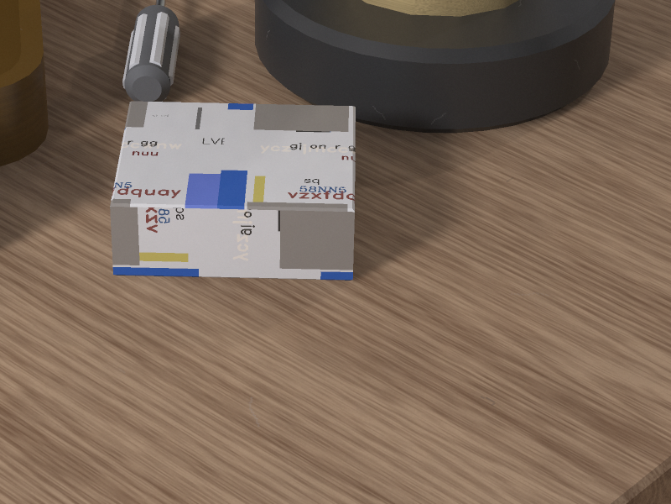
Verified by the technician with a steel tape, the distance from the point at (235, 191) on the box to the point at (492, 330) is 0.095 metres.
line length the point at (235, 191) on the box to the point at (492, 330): 0.095 metres
